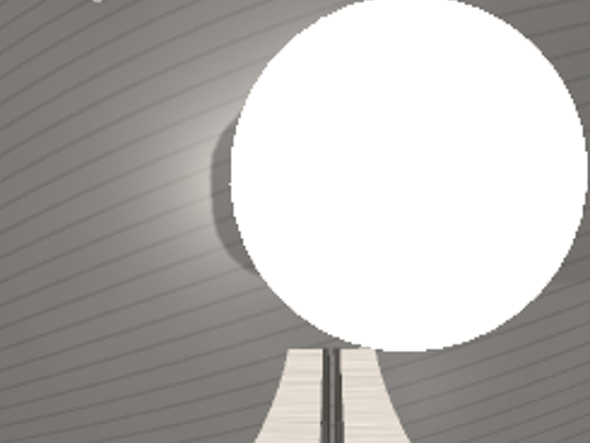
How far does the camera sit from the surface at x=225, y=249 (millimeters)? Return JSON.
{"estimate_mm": 182}
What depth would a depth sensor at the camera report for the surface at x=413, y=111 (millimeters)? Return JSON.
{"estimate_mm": 161}
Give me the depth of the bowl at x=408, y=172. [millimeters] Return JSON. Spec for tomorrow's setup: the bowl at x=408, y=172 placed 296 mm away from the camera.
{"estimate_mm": 166}
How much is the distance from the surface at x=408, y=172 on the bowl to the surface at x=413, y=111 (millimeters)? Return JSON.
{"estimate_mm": 20}
